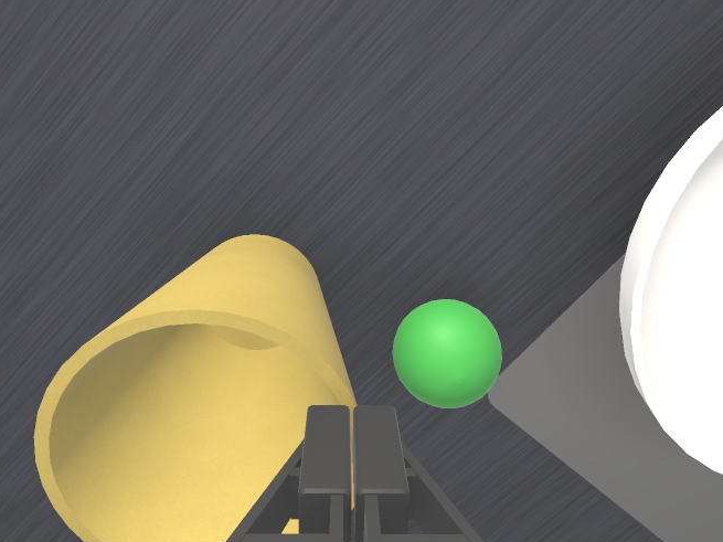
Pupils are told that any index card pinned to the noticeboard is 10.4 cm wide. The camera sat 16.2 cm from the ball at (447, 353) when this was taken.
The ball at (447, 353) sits 16.2 cm from the camera.
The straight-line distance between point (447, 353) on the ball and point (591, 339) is 7.3 cm.
